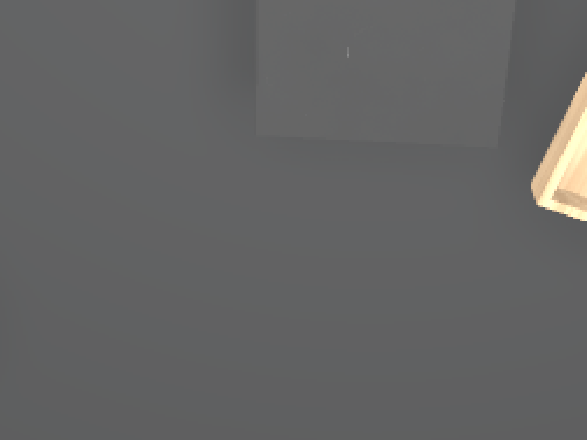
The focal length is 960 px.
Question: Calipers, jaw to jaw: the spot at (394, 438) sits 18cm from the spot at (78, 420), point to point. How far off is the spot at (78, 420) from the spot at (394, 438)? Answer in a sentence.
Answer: The answer is 18cm.

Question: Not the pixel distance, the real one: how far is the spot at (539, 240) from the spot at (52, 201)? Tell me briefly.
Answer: Straight line: 24.8cm.

